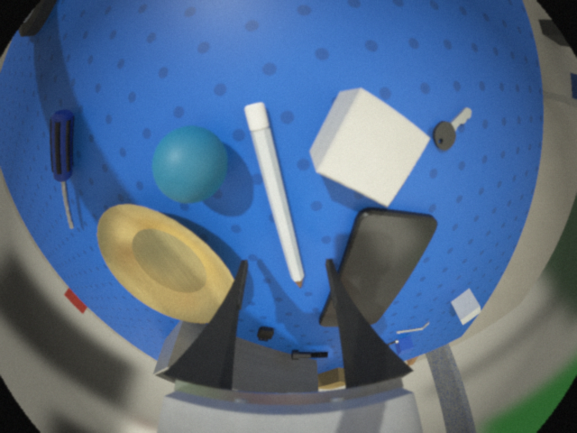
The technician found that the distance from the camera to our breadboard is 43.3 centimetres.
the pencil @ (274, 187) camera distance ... 11.1 centimetres
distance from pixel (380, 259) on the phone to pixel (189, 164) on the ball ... 13.8 centimetres
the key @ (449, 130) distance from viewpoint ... 9.3 centimetres
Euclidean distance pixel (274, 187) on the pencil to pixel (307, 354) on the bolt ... 24.8 centimetres
